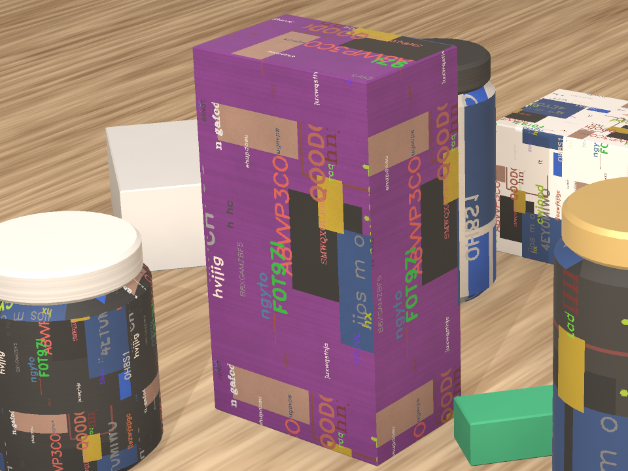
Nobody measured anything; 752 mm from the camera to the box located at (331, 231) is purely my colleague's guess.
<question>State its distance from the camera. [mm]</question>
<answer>roughly 830 mm</answer>
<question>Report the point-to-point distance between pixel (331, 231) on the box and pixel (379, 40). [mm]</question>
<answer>roughly 87 mm</answer>
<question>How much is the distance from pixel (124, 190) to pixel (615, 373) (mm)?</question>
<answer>roughly 384 mm</answer>
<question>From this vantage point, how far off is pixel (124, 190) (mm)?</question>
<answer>roughly 1053 mm</answer>
